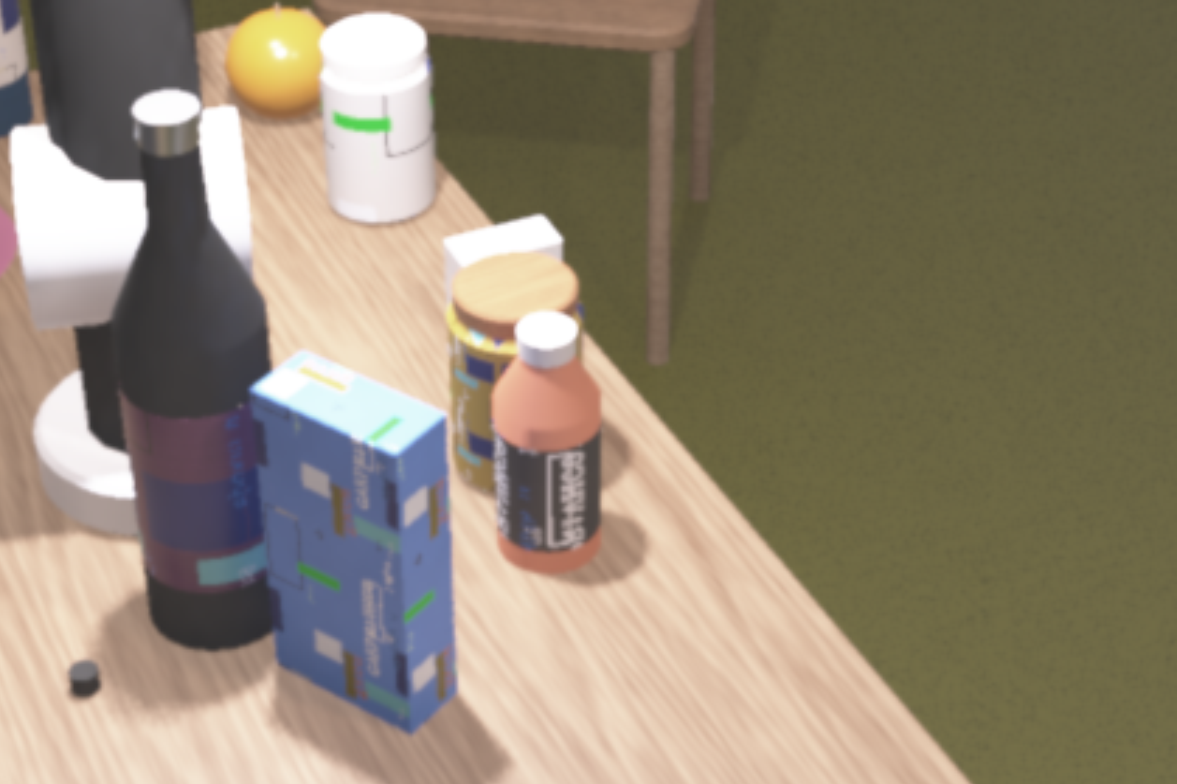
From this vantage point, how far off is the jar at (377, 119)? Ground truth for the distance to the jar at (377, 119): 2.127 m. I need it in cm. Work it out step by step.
Depth = 212.7 cm (from the question)
So the depth is 212.7 cm.
